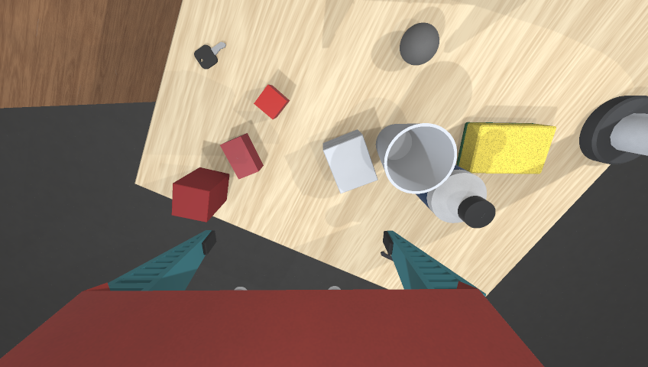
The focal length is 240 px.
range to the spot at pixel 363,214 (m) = 0.38
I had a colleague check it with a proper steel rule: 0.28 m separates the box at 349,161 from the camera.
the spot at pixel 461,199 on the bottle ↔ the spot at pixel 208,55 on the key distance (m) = 0.32
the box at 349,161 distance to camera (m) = 0.28
